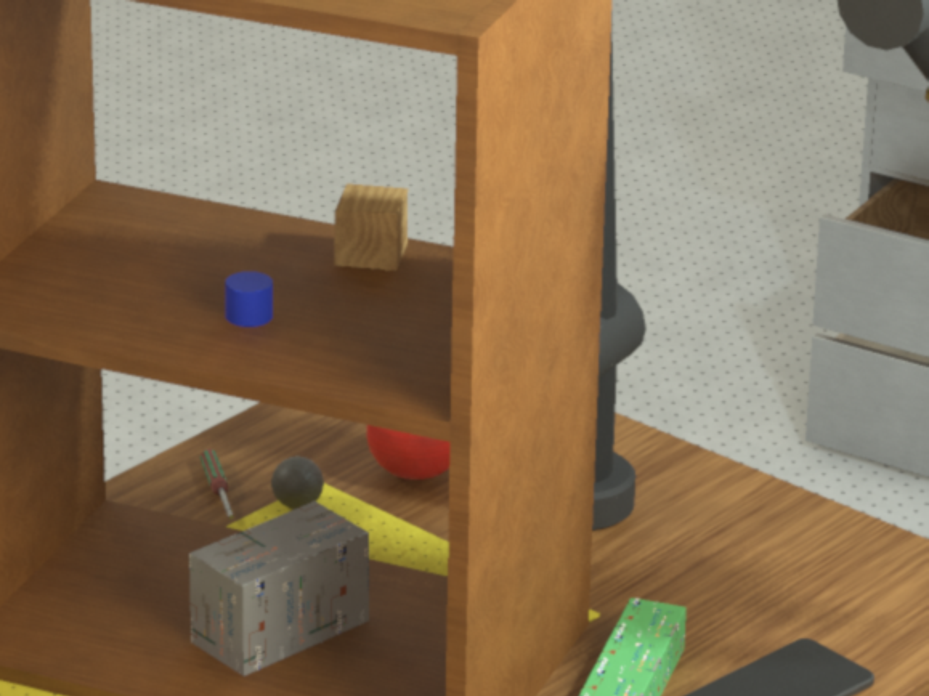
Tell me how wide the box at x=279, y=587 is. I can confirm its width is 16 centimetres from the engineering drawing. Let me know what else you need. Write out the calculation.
Real span = 16.0 cm (given)
So the width is 16.0 cm.
